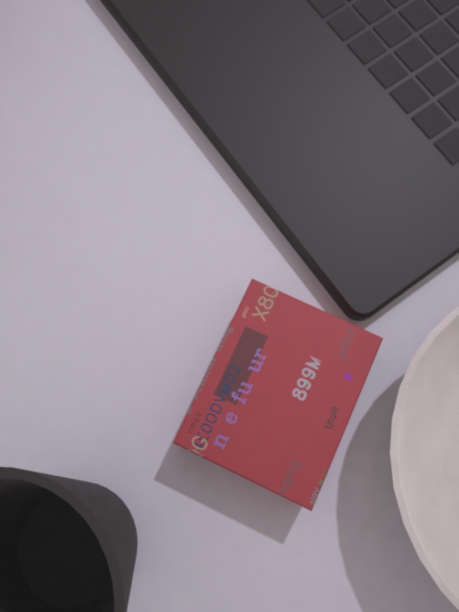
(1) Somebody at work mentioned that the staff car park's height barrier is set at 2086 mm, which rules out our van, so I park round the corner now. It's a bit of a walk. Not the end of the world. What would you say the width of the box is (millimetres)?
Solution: 68
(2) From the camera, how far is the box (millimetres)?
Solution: 255
